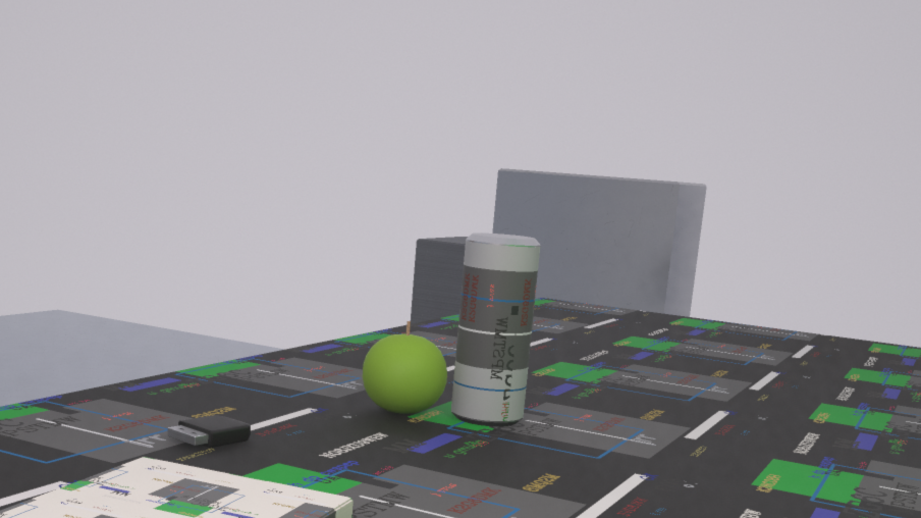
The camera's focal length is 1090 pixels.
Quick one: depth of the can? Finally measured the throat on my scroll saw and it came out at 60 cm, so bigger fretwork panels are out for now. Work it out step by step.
Physical size ≈ 5.1 cm
Opposite edges: (458, 326), (531, 333)
Size in pixels = √((531 − 458)² + (333 − 326)²) = 73 px
Depth = focal length × physical size / size in pixels = 1090 × 5.1 / 73 = 76.2 cm
